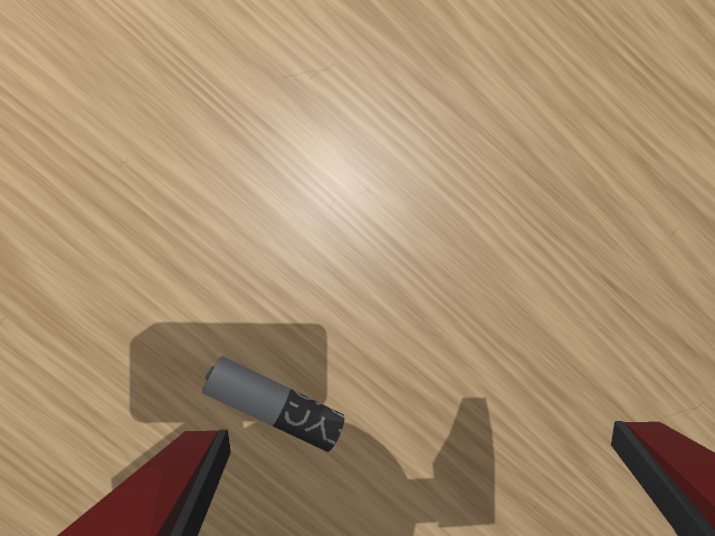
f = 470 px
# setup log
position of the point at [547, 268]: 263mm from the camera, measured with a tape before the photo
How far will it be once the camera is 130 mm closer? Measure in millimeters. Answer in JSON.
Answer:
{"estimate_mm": 133}
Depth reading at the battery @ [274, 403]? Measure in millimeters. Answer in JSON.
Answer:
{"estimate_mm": 225}
